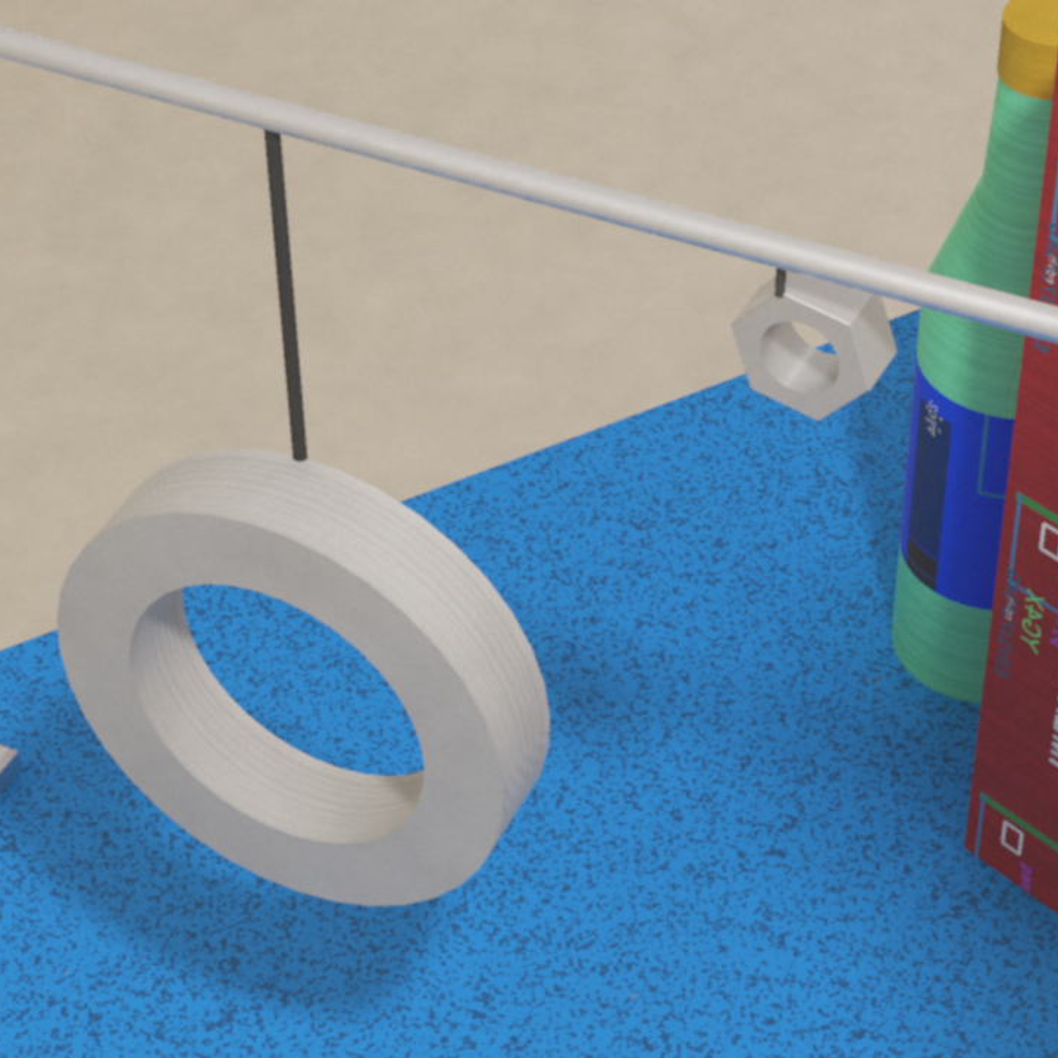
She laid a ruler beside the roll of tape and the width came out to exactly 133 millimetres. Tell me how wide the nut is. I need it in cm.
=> 3.4 cm
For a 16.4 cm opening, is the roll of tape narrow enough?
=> yep
